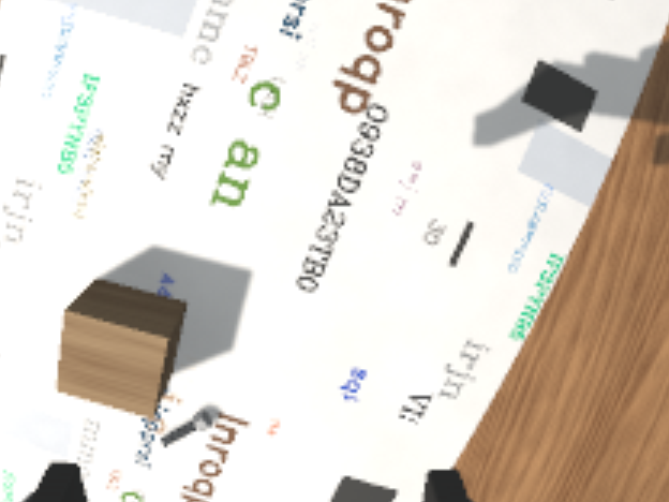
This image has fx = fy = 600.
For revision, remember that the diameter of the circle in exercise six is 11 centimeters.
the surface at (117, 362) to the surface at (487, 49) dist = 22 centimeters.
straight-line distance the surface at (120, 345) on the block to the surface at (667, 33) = 30 centimeters.
